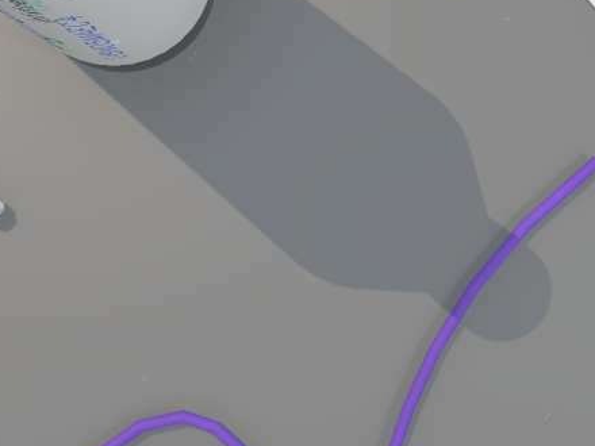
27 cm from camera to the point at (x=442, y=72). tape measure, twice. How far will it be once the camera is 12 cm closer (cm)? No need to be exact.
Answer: 15 cm
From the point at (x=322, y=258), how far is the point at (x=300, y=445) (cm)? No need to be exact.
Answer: About 7 cm
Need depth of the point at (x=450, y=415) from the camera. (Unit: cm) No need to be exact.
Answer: About 28 cm
